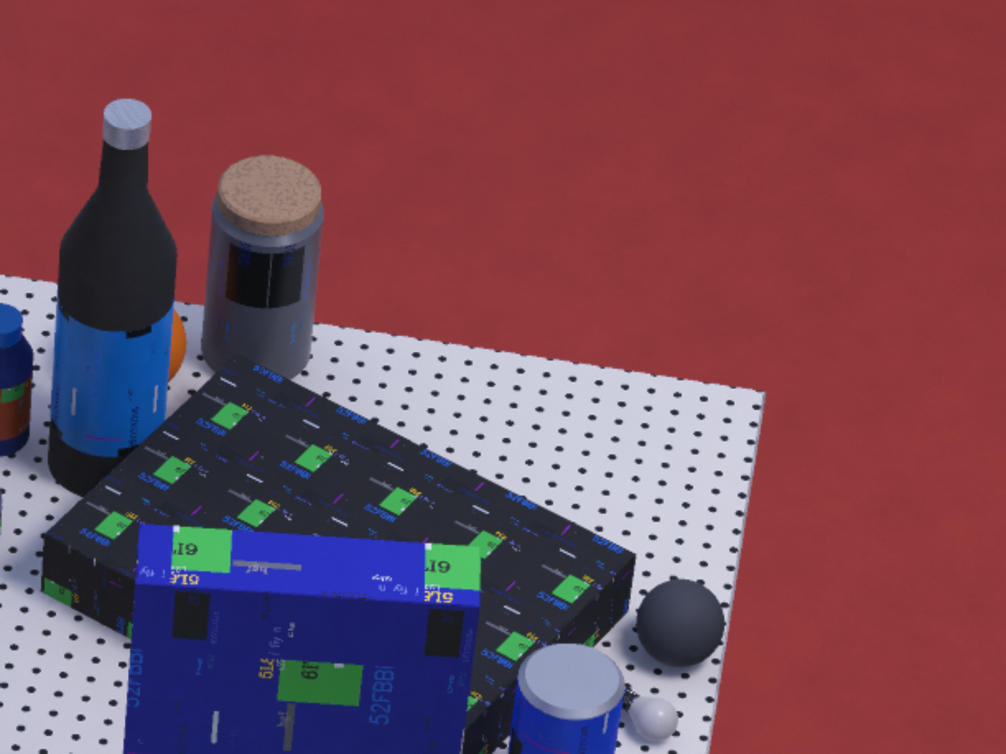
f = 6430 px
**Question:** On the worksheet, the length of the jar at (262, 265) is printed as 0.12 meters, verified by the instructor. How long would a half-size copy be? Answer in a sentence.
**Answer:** That comes to 0.06 meters.

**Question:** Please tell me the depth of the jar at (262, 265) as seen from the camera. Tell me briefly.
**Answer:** 3.64 meters.

